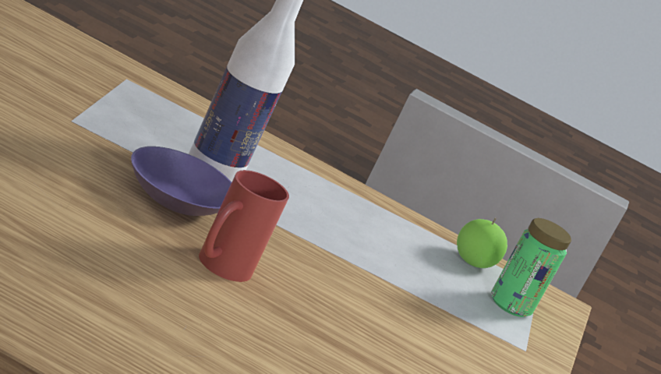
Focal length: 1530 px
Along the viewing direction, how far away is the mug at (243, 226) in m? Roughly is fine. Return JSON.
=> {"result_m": 1.7}
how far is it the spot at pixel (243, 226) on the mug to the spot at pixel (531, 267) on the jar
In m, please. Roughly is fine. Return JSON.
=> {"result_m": 0.4}
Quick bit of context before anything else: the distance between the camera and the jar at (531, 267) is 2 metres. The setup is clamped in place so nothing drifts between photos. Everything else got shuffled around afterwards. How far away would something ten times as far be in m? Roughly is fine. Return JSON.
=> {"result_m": 20}
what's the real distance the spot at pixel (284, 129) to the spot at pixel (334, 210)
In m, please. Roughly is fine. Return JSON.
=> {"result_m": 3}
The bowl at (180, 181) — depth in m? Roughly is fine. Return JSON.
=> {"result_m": 1.9}
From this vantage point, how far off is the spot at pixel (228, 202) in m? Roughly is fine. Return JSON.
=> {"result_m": 1.8}
